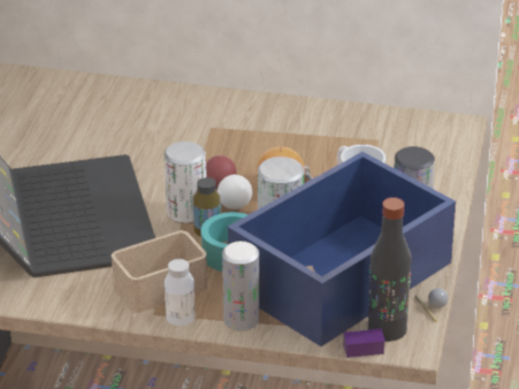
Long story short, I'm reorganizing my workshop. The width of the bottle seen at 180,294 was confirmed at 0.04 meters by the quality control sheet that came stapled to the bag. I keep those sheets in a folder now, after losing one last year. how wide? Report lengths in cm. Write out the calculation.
Physical span ≈ 4.0 cm (your figure)
Answer: 4.0 cm
